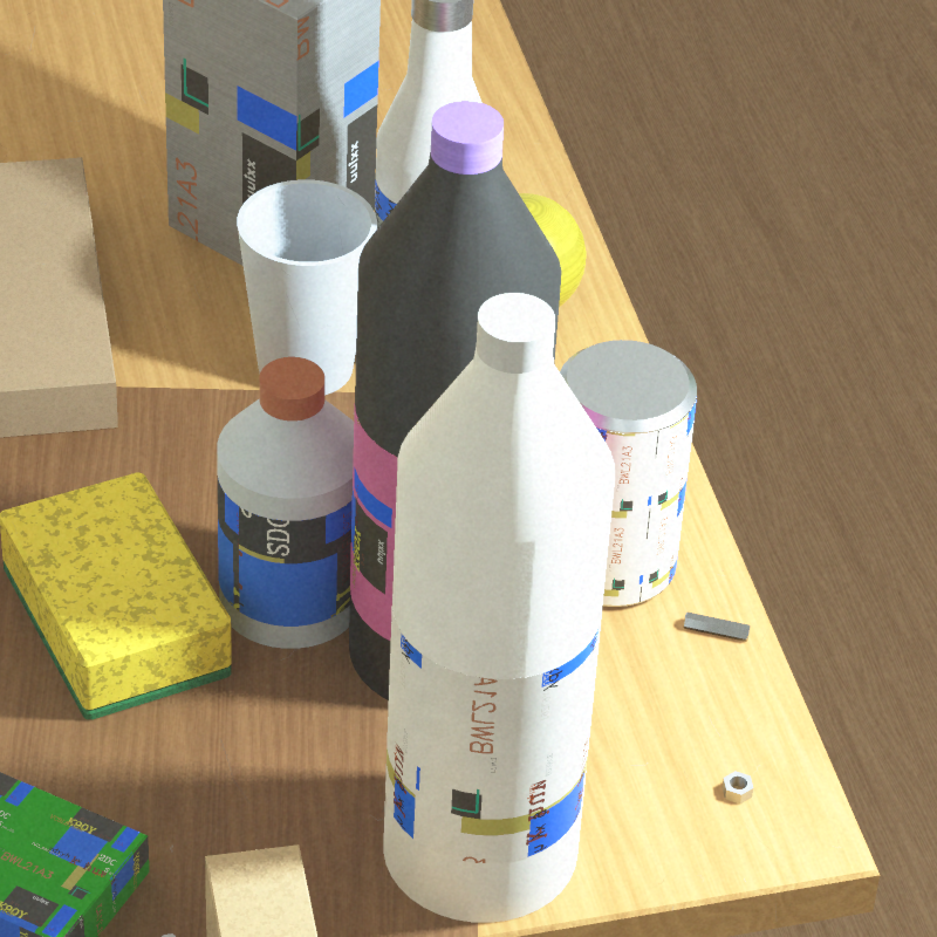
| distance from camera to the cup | 1.6 m. |
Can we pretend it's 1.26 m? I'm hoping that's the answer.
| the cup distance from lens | 1.6 m. |
